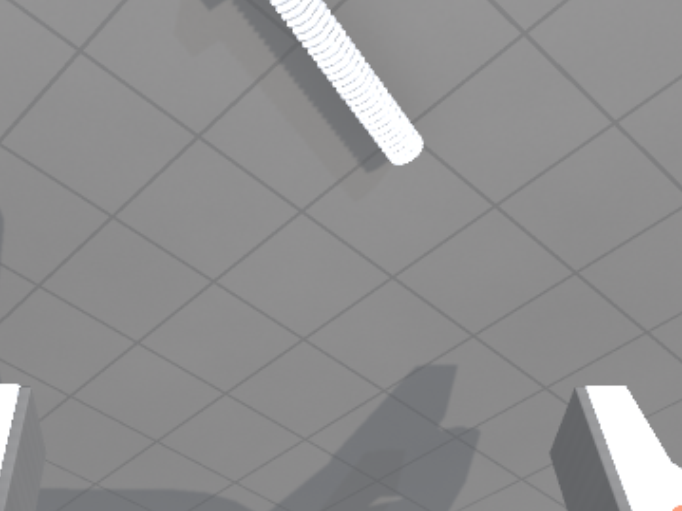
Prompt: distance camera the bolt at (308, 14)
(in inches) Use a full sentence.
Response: Measured from the camera, the bolt at (308, 14) is 4.7 inches away.

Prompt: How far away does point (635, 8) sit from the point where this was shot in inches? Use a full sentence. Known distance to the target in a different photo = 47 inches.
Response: Measured from the camera, point (635, 8) is 5.1 inches away.

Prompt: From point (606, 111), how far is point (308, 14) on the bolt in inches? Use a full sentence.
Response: Point (308, 14) on the bolt and point (606, 111) are 2 inches apart.

